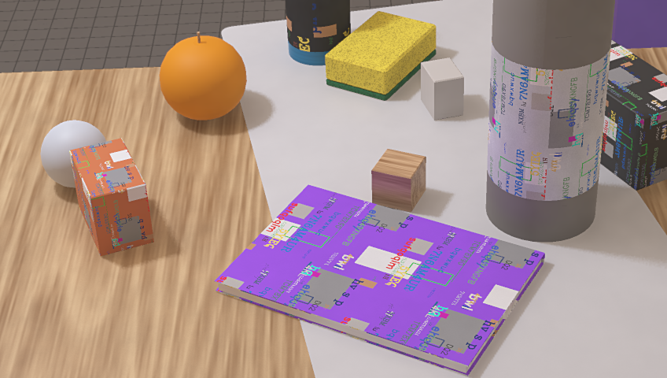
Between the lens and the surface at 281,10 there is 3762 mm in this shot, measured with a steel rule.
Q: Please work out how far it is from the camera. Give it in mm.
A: 3762
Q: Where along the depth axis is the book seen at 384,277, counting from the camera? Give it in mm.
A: 1139
